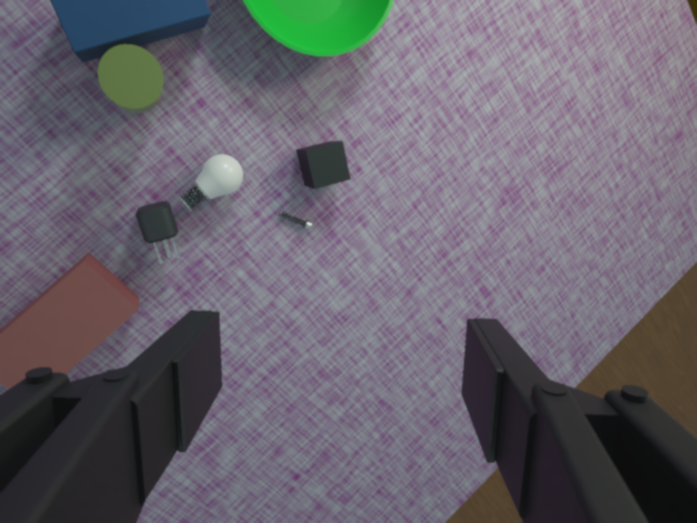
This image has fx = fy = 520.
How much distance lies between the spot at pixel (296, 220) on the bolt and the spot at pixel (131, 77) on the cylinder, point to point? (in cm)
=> About 16.6 centimeters, straight-line.
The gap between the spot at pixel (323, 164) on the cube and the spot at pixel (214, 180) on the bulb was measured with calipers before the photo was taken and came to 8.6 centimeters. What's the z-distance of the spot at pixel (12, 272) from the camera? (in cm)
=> 38.4 centimeters.
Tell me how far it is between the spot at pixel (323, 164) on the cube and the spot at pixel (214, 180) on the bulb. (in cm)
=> According to the information above, 8.6 centimeters.
